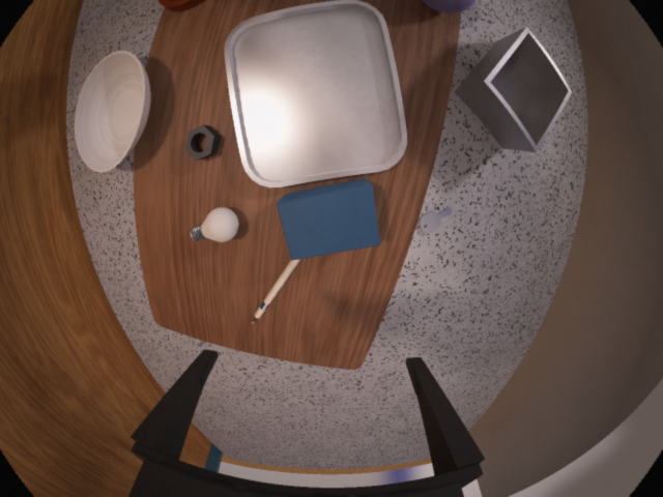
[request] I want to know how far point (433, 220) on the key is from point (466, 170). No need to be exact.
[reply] Around 7 cm.
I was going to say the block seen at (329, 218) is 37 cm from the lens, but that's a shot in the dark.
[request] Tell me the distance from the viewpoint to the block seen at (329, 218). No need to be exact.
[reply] Around 20 cm.
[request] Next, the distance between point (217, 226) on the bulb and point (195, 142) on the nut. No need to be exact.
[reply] Around 9 cm.
